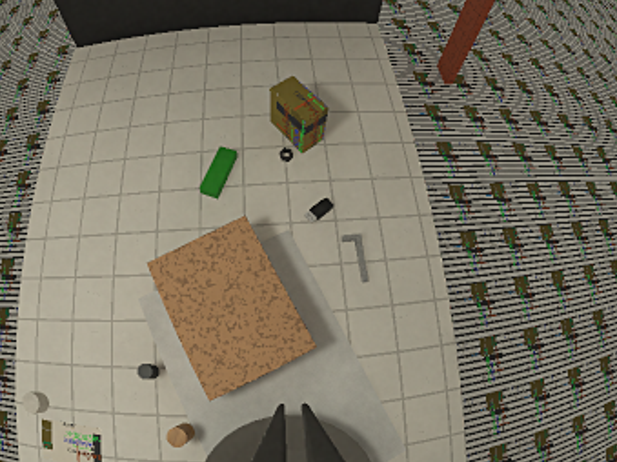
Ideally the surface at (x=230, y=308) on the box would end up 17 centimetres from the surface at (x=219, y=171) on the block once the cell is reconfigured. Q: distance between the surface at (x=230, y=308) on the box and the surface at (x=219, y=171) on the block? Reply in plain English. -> approx 18.4 centimetres
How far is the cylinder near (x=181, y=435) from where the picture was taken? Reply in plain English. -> Approximately 34.2 centimetres.
